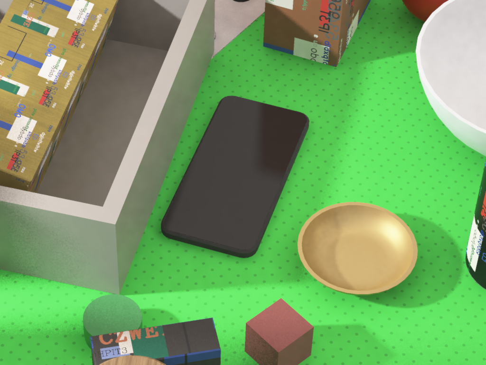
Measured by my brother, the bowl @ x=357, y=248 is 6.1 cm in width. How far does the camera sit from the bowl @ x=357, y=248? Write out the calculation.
Real size = 6.1 cm (your figure)
Endpoints: (298, 248), (417, 248)
Size in the image = 417 - 298 = 119 px
Focal length ≈ 1460 px
Distance = focal length × real size / size in the image = 1460 × 6.1 / 119 = 74.8 cm
